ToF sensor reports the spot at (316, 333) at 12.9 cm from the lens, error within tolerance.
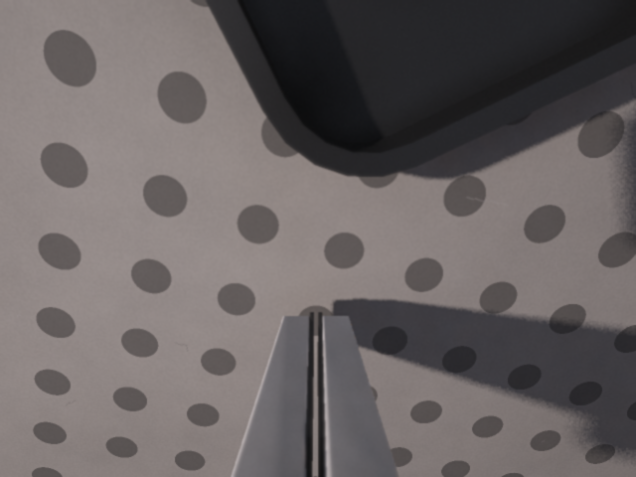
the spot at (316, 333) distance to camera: 12.9 cm.
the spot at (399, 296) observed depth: 12.3 cm.
